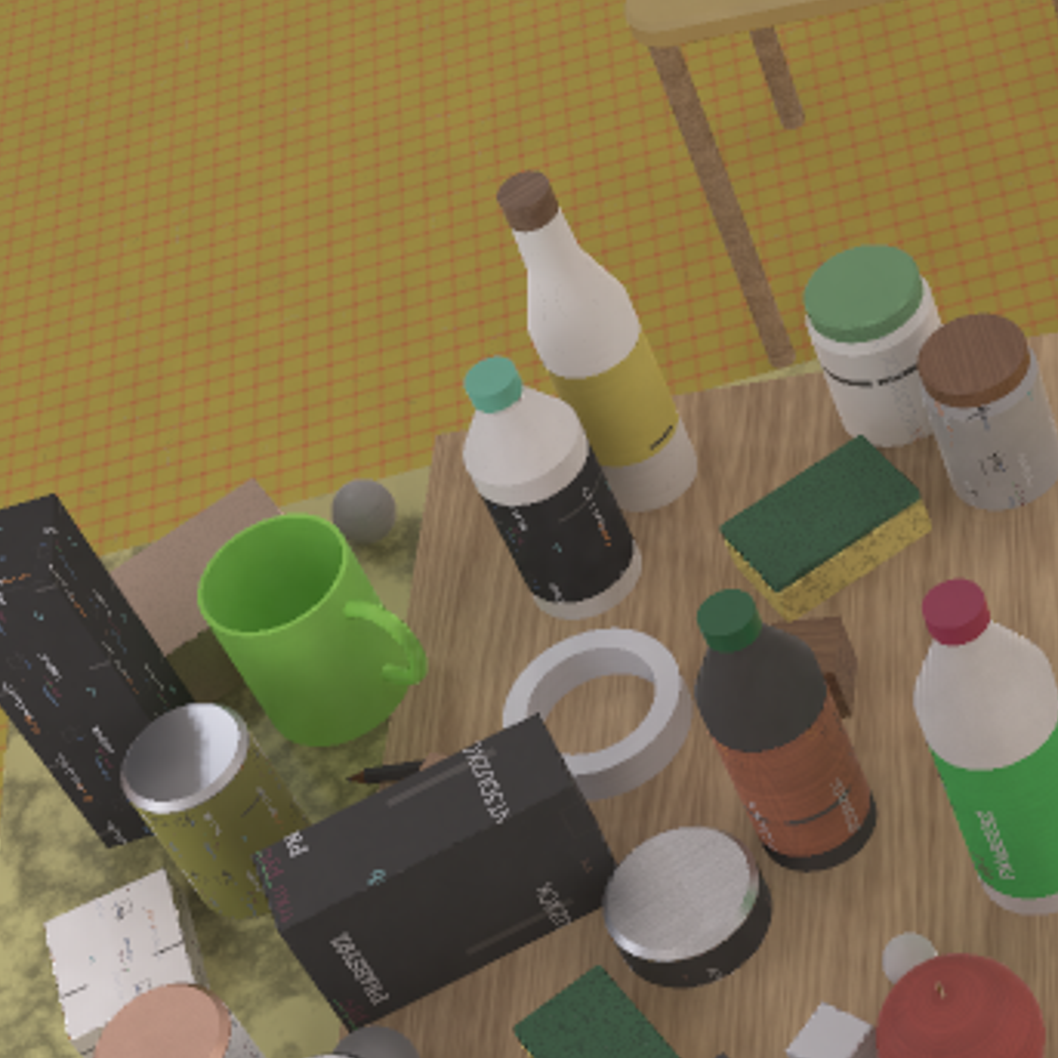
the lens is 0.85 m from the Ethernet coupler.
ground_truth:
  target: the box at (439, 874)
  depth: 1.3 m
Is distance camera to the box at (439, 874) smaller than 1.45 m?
Yes
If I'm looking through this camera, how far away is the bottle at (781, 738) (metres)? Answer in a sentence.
Along the camera's viewing axis, the bottle at (781, 738) is 1.26 m out.
